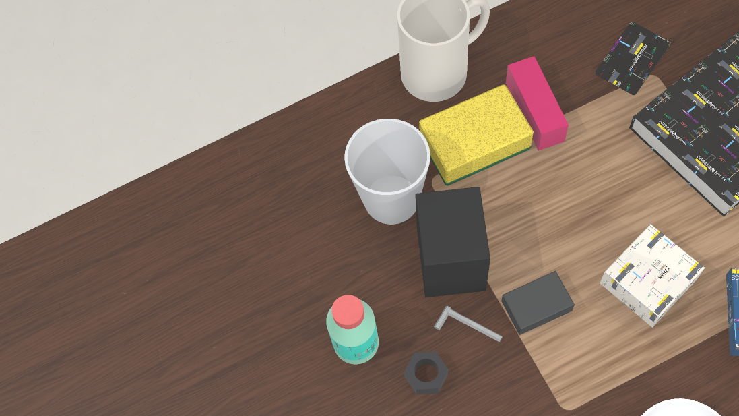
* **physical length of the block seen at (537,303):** 6.6 cm
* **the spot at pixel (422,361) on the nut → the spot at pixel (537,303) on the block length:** 13.3 cm
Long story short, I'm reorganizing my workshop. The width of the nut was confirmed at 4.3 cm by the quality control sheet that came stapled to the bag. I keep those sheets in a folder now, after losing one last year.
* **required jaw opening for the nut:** 4.3 cm
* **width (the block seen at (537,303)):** 4.5 cm
